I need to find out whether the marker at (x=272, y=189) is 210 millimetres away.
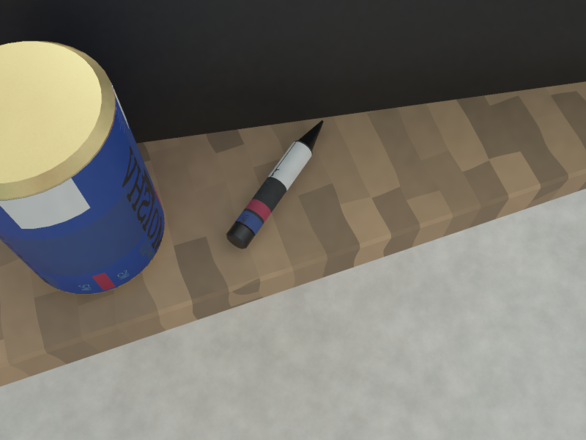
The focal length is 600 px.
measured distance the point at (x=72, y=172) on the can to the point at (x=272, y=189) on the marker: 126 millimetres.
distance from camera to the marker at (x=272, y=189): 321 millimetres.
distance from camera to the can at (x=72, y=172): 217 millimetres.
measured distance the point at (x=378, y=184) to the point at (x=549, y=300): 1098 millimetres.
